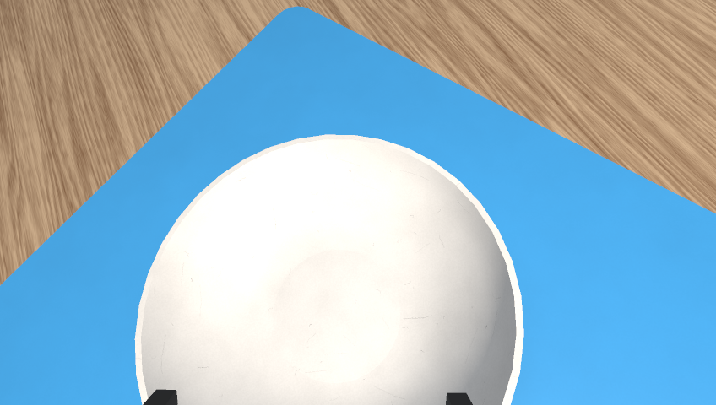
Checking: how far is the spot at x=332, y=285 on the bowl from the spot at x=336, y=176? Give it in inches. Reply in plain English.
~2.5 inches

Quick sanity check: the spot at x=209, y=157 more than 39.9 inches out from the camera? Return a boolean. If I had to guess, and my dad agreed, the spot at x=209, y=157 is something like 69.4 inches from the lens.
false

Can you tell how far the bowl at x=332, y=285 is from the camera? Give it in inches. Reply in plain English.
It's about 8.8 inches away.

